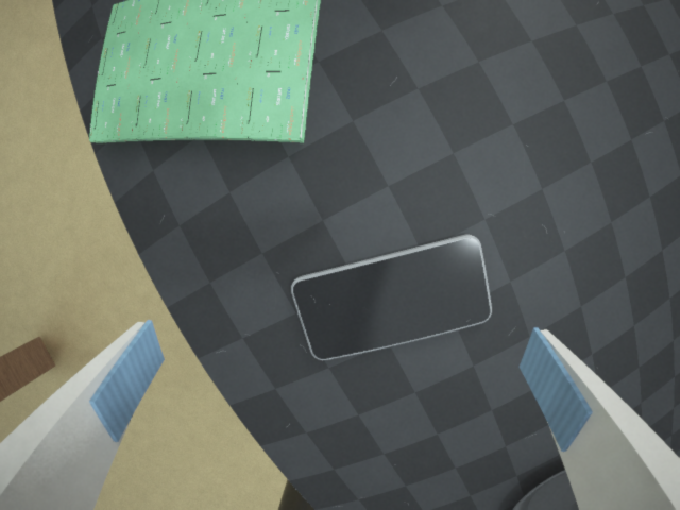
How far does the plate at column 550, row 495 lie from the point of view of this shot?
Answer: 286 millimeters
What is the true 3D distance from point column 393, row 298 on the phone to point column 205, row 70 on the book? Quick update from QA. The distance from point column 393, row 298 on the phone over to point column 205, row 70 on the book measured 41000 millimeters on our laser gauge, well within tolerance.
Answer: That 41000 millimeters doesn't fit this picture. I'd estimate 224 millimeters.
